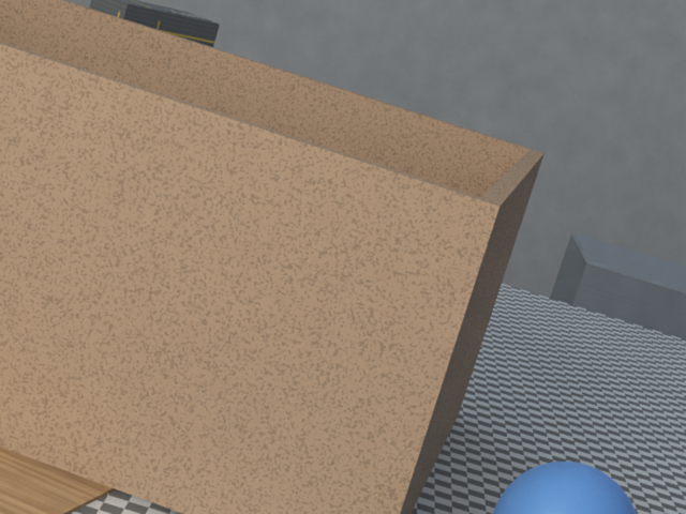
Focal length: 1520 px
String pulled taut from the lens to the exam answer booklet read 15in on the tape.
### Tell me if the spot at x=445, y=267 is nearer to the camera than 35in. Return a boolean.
True

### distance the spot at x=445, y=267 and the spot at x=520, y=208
Around 8in

